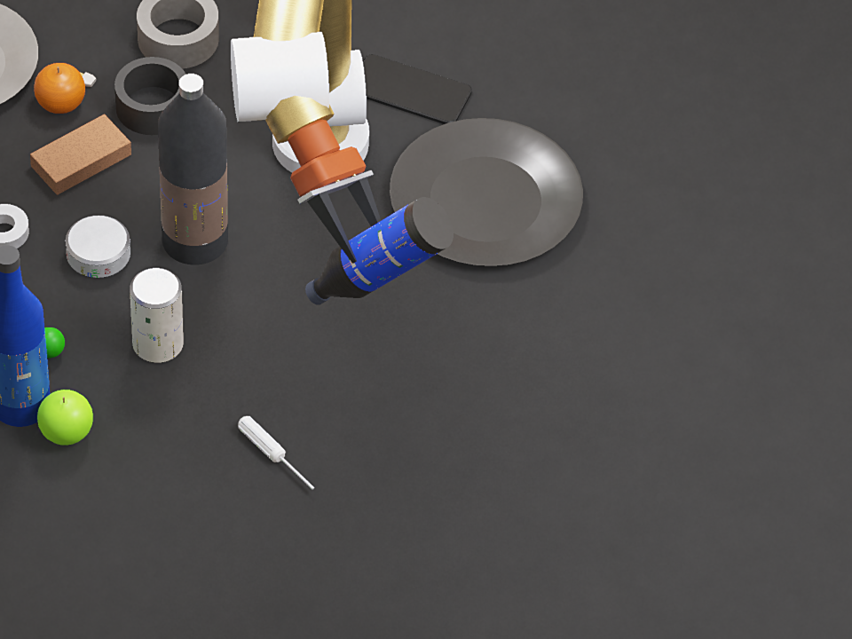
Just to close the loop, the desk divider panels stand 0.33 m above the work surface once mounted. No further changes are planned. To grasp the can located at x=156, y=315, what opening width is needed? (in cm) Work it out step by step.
Depth ≈ 436.0 cm
Edge pixels: (131, 316), (182, 314)
Size in the image = √((182 − 131)² + (316 − 314)²) = 51 px
Focal length ≈ 3420 px
Physical size = depth × size in the image / focal length = 436.0 × 51 / 3420 = 6.5 cm
